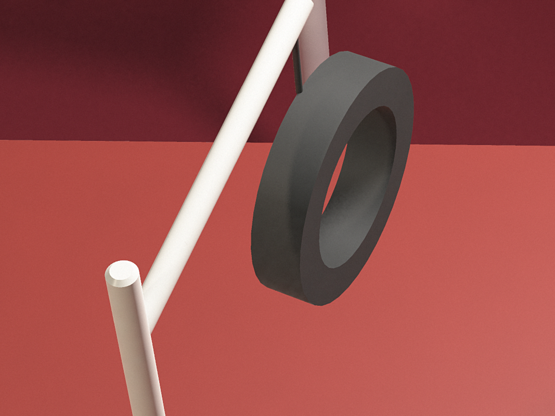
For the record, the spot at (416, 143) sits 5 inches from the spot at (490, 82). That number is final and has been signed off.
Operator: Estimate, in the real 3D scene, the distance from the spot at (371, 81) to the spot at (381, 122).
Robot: Around 2.4 inches.
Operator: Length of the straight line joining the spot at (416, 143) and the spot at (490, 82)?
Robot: 5 inches.
